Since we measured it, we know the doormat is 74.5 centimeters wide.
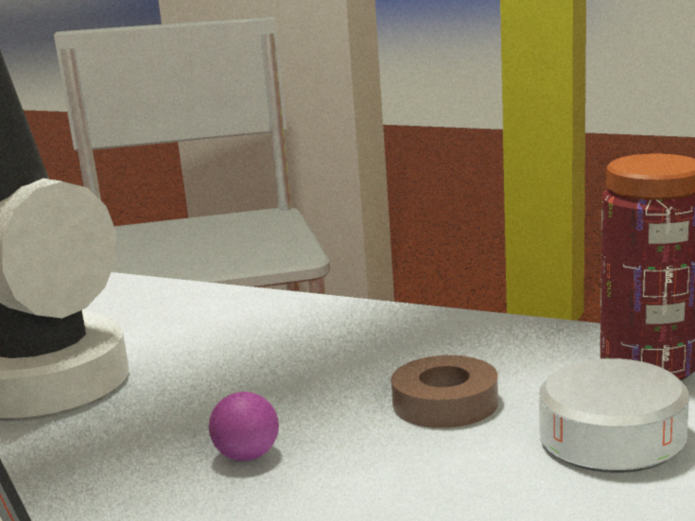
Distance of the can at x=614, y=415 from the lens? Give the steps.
Physical span ≈ 8.2 cm
Edges: (539, 415), (687, 415)
Apparent span = 687 - 539 = 148 px
Focal length ≈ 1080 px
Distance = focal length * physical span / apparent span = 1080 * 8.2 / 148 = 59.8 cm
